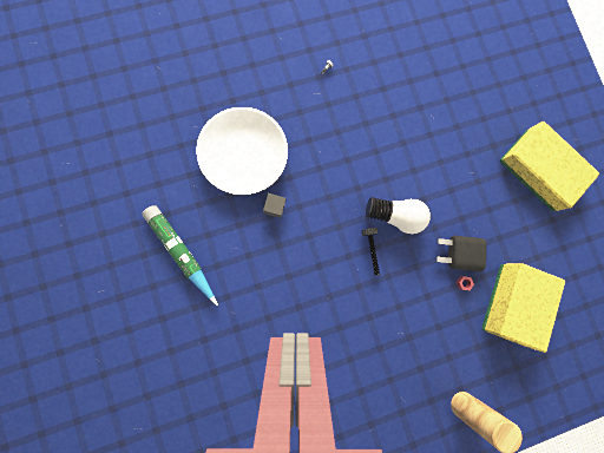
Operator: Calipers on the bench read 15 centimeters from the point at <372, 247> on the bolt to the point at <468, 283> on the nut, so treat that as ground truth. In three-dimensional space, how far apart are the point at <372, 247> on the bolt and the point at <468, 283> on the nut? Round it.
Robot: 15 centimeters
